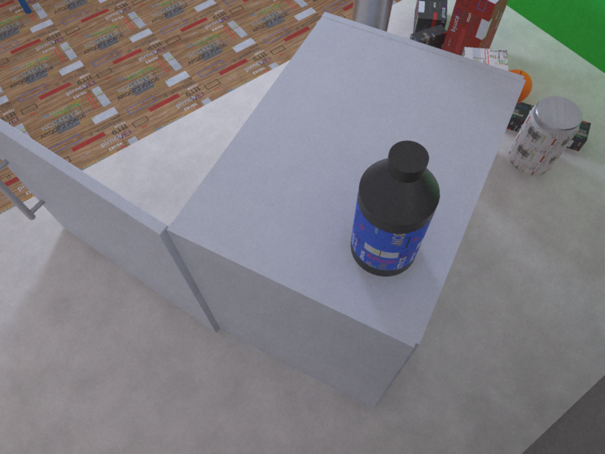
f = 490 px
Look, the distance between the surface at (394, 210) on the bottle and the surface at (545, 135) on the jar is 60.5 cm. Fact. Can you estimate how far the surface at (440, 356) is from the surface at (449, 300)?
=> Around 10 cm.
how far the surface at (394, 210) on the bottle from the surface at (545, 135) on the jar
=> 60.5 cm.
